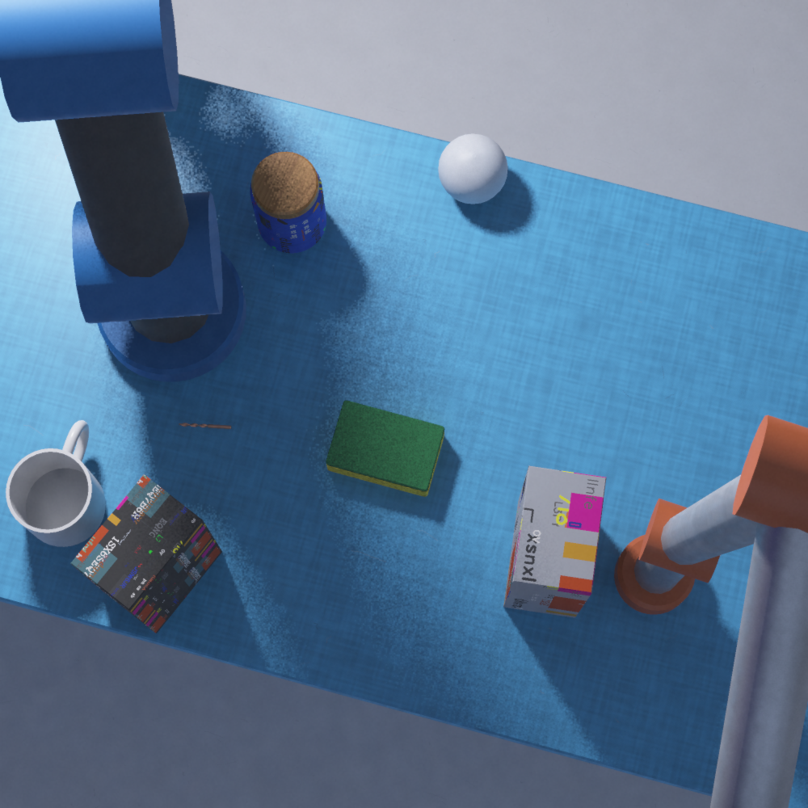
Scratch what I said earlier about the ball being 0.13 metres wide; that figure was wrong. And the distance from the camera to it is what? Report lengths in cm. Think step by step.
Actual size: about 6.5 cm
Edge pixels: (448, 193), (497, 144)
Size in the image = sqrt((497 - 448)^2 + (193 - 144)^2) = 69 px
Focal length: about 1810 px
Depth = focal length * actual size / size in the image = 1810 * 6.5 / 69 = 170.5 cm
